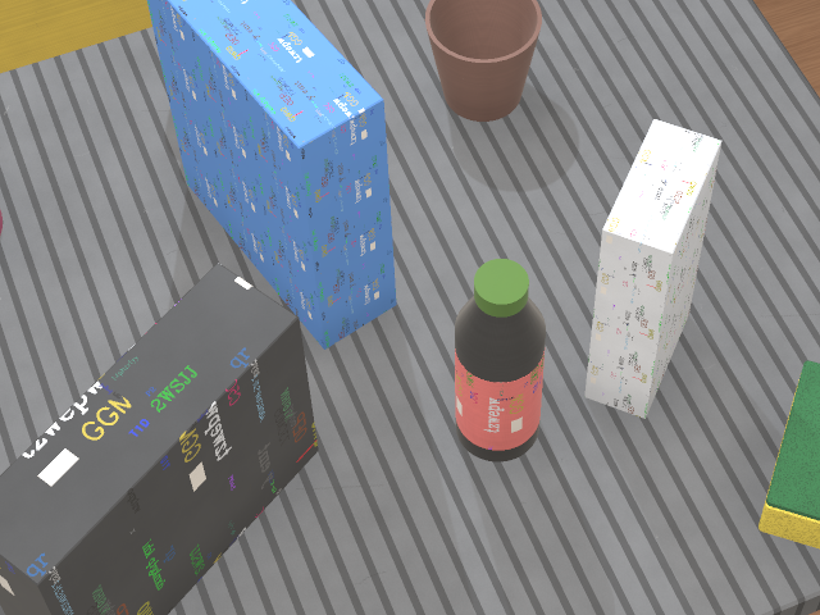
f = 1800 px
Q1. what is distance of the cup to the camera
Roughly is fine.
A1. approximately 49 in

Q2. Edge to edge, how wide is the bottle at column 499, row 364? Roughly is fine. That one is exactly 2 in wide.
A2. 2 in

